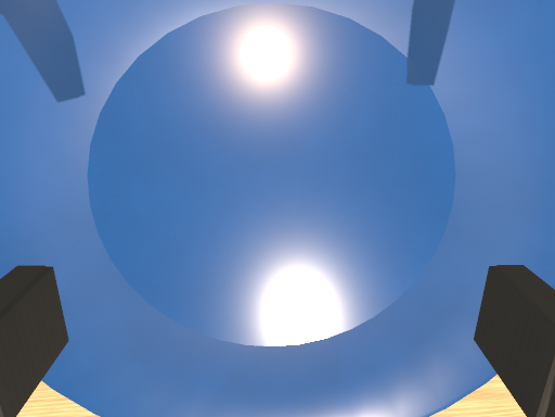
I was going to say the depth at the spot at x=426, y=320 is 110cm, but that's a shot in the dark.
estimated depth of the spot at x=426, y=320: 18.8cm
